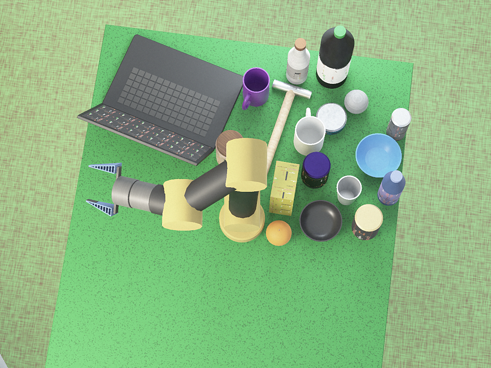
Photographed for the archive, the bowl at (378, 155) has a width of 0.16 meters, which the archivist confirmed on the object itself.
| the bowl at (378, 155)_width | 0.16 meters |
